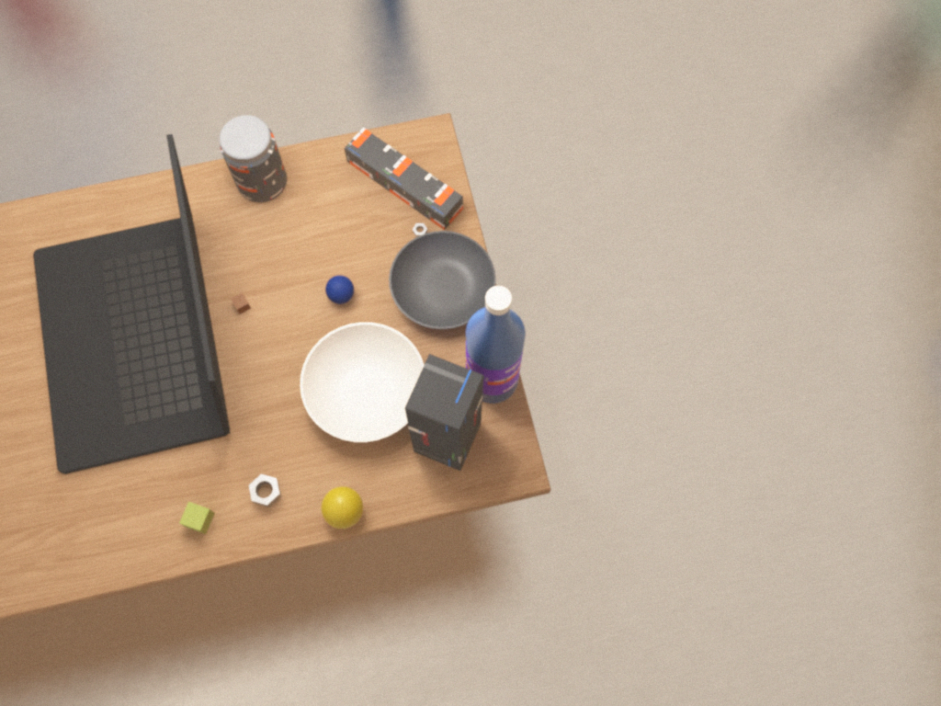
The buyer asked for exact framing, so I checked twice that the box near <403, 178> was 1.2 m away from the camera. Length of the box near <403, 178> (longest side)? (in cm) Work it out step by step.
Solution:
Distance from the camera ≈ 120.0 cm, as given
Opposite edges: (351, 141), (457, 215)
Span in pixels = √((457 - 351)² + (215 - 141)²) = 129 px
Focal length ≈ 980 px
True span = distance from the camera · span in pixels / focal length = 120.0 · 129 / 980 = 15.8 cm
